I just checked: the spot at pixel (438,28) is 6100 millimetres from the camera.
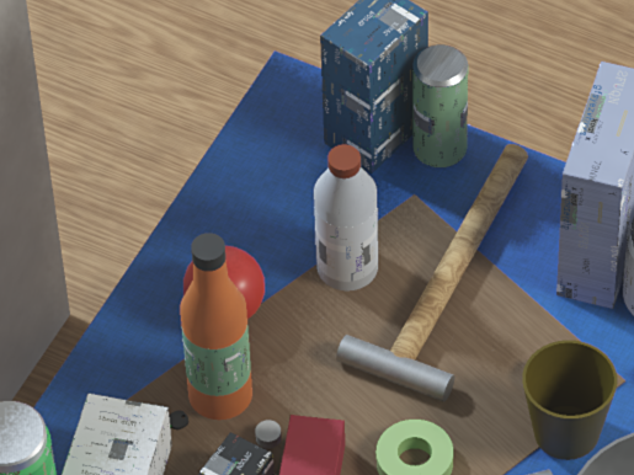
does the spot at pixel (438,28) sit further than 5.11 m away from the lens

yes

